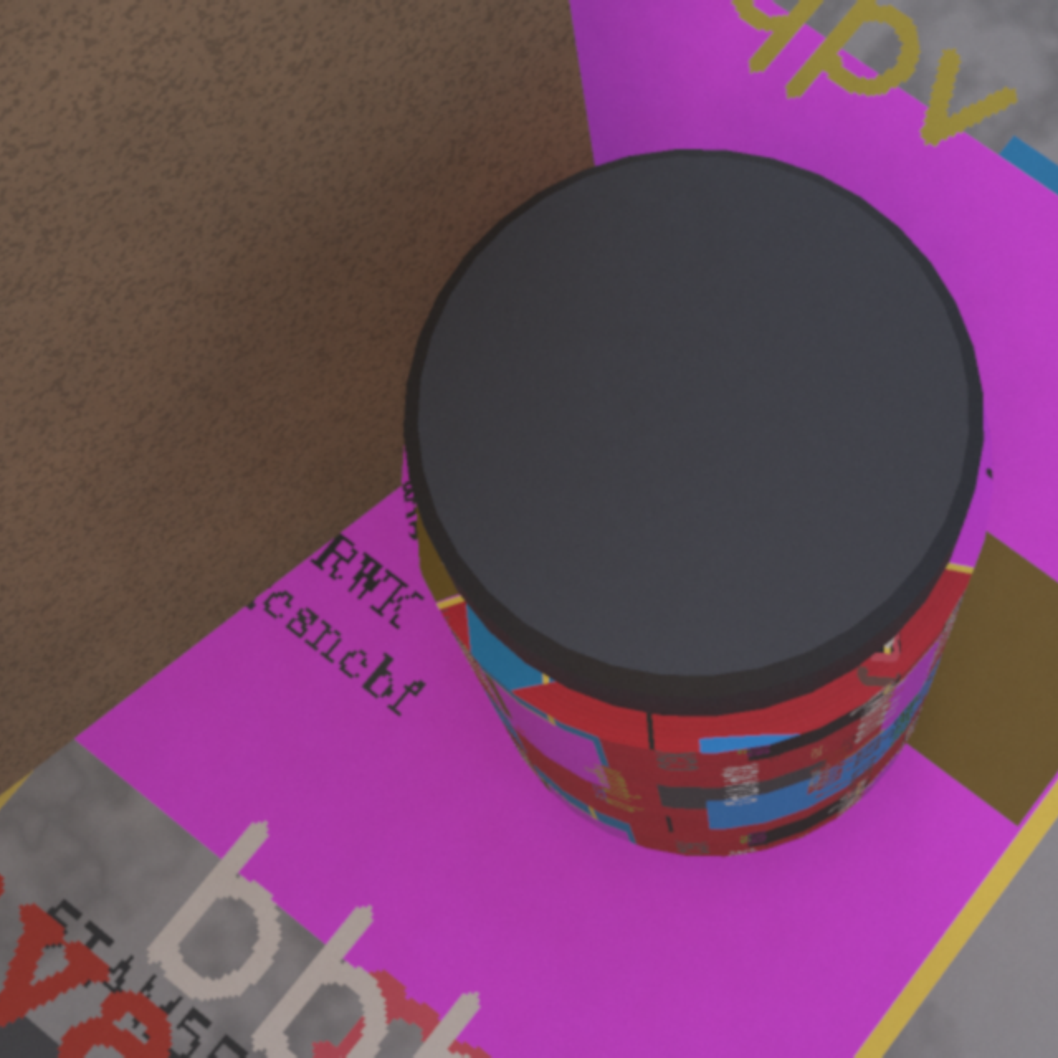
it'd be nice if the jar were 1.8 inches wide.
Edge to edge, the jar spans 2.8 inches.
